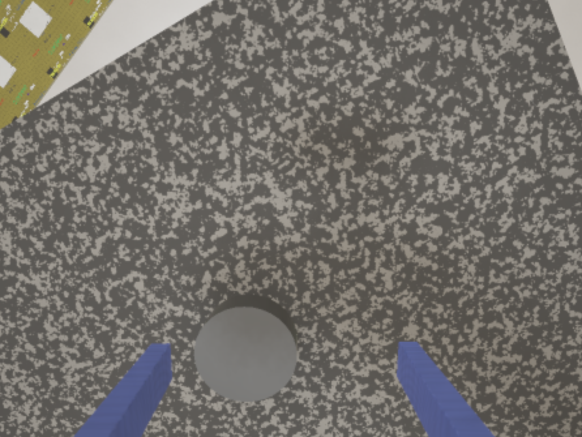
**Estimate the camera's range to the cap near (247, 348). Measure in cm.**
22.5

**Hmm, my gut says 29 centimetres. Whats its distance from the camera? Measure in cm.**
22.5

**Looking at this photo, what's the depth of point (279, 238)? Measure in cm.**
23.8

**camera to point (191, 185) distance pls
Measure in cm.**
23.5

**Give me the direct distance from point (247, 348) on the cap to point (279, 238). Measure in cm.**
6.6

